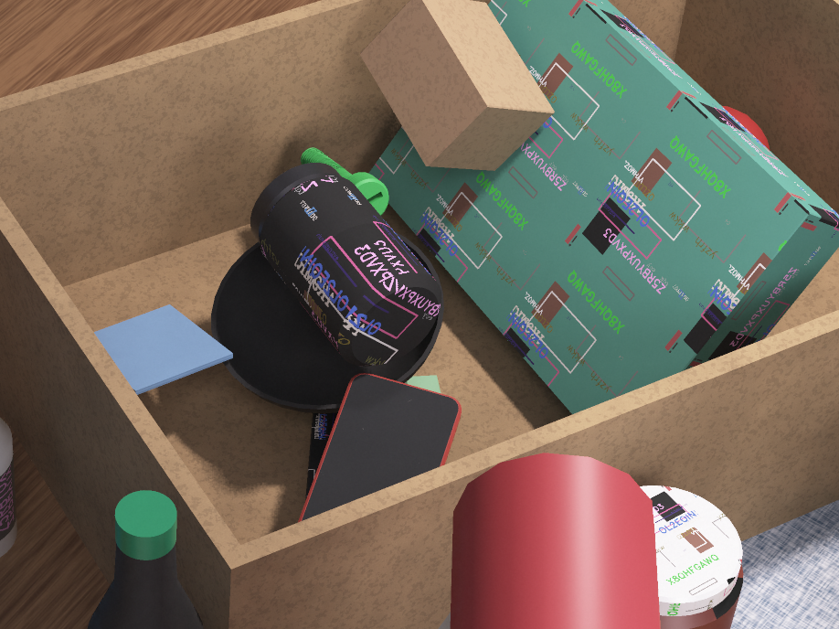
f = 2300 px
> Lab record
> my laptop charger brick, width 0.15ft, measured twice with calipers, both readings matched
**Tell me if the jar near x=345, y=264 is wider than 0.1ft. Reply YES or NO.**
YES.

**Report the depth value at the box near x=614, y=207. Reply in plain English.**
The range from the camera to the box near x=614, y=207 is 4.7ft.

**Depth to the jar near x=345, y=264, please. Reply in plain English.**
In camera coordinates, the jar near x=345, y=264 has a depth of 4.5ft.

